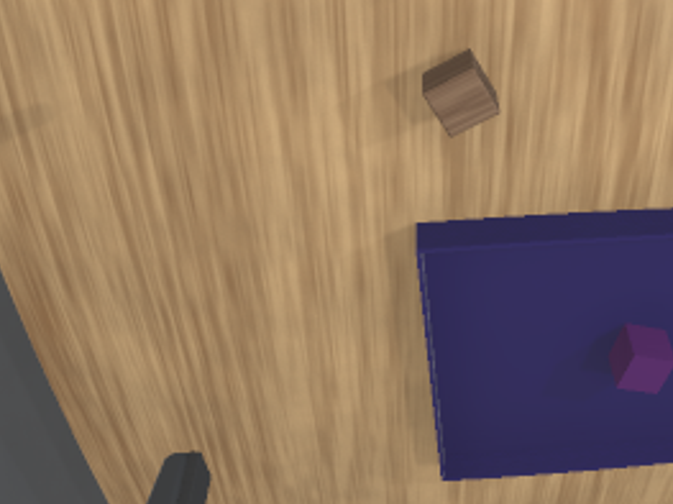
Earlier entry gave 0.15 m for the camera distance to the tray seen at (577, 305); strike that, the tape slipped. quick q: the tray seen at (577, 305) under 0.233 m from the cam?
Nope
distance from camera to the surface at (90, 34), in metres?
0.362
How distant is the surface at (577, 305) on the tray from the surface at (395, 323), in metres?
0.11
